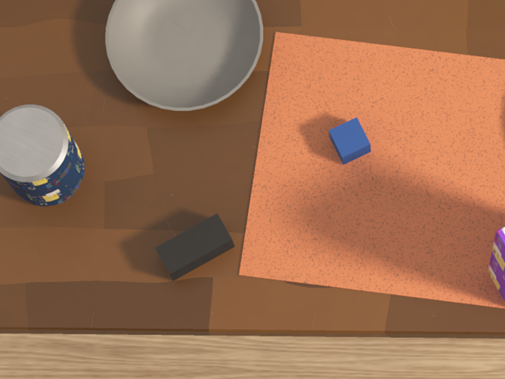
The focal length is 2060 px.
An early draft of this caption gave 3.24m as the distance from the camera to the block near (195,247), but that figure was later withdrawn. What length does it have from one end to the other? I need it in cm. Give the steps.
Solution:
Distance ≈ 195.1 cm
Edge pixels: (163, 264), (226, 229)
Span in the image = √((226 − 163)² + (264 − 229)²) = 72 px
Actual span = distance × span in the image ÷ focal length = 195.1 × 72 ÷ 2060 = 6.8 cm
